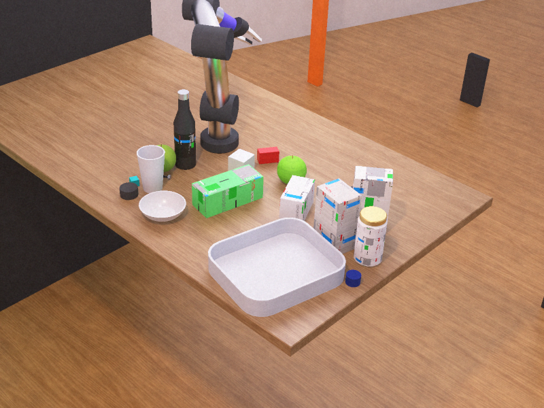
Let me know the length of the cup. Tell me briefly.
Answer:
Estimated 13 cm.
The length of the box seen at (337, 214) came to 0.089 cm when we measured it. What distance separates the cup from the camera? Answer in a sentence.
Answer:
It's about 214 cm away.
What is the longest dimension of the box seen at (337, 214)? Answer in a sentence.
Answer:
That 0.089 cm doesn't fit this picture. I'd estimate 16 cm.
